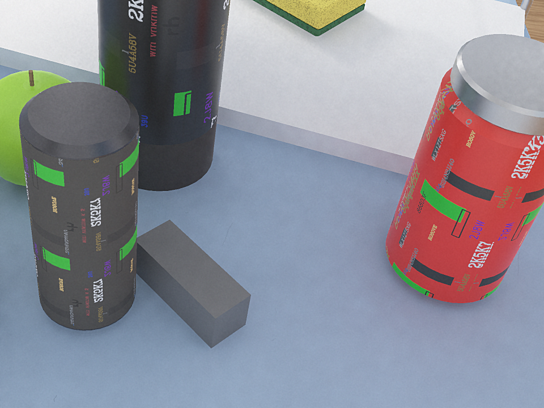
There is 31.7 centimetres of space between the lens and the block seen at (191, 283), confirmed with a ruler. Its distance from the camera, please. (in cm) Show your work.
Depth ≈ 31.7 cm (from the question)
Answer: 31.7 cm
